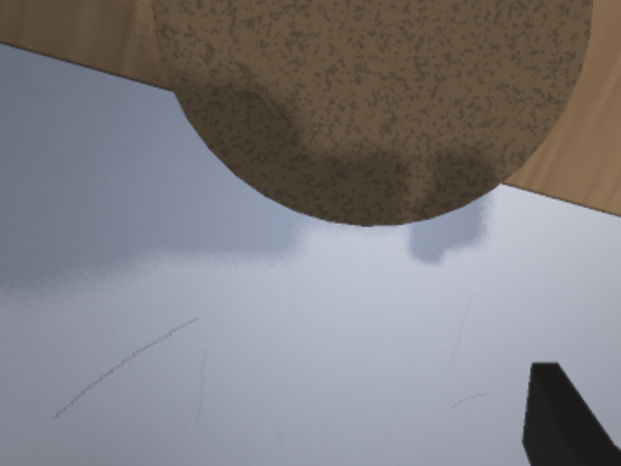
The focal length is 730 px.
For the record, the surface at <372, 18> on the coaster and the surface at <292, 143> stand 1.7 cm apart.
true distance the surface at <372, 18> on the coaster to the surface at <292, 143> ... 1.7 cm.
